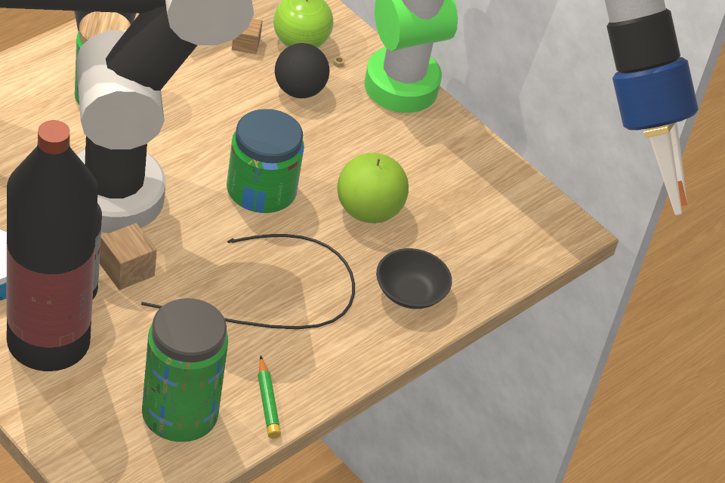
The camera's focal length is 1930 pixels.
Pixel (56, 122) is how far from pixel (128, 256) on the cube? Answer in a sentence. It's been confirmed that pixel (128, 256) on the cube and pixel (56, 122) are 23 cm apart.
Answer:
Measured point to point, pixel (128, 256) on the cube and pixel (56, 122) are 23 cm apart.
